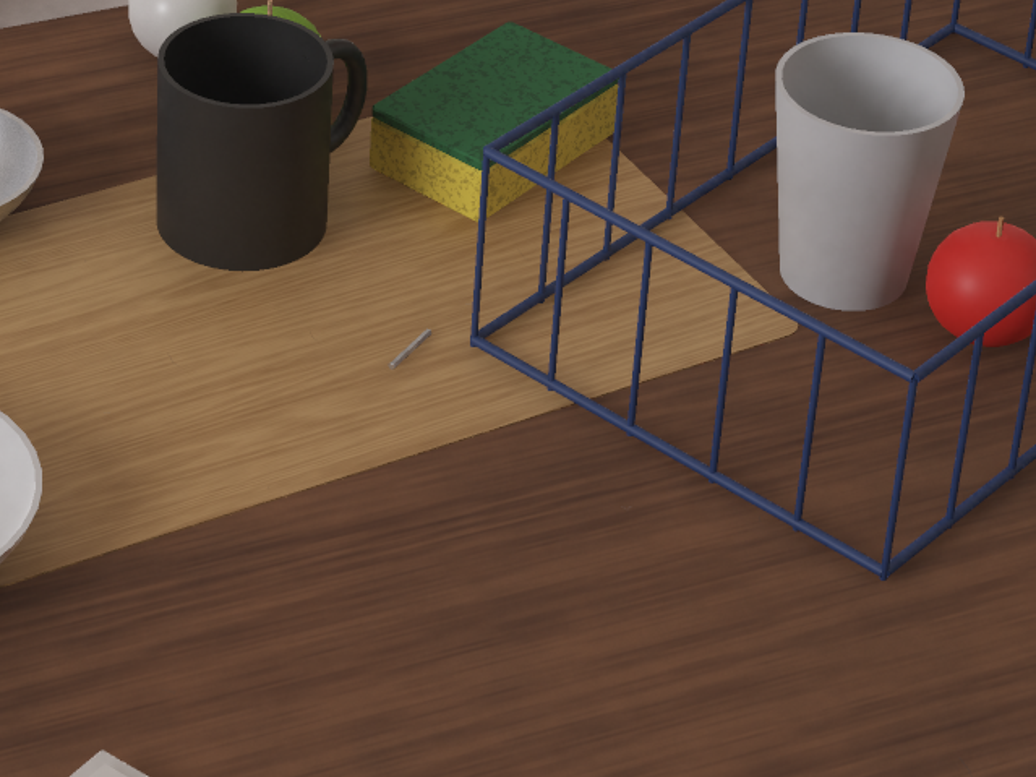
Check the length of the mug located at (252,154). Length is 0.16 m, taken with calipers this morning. 0.16 m
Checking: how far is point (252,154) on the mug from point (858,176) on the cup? 0.36 m
